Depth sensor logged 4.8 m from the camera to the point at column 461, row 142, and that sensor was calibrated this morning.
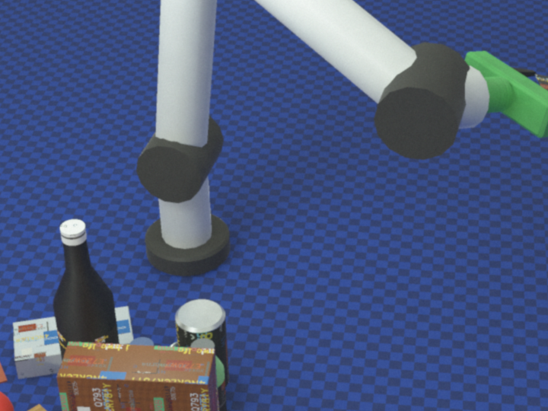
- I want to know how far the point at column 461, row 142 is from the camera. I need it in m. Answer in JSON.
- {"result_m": 4.8}
